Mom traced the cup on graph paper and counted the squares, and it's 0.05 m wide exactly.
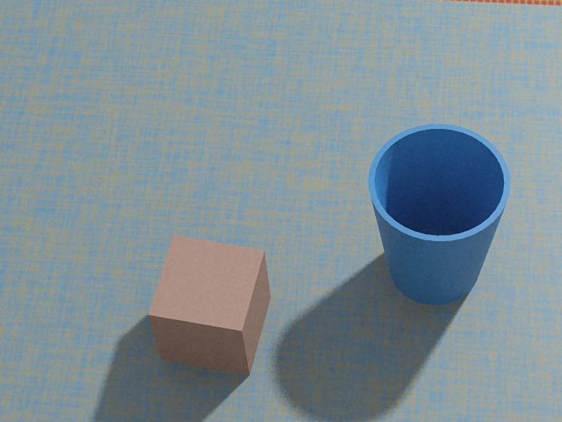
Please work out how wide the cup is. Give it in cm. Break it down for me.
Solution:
Real span: about 5.0 cm, as given
Answer: 5.0 cm
